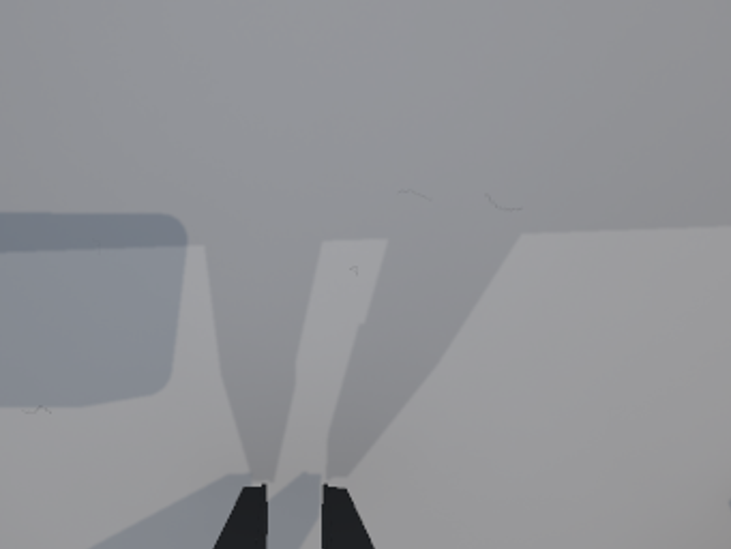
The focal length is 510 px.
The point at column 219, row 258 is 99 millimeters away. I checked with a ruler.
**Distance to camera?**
99 millimeters.

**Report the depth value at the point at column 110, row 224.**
93 millimeters.

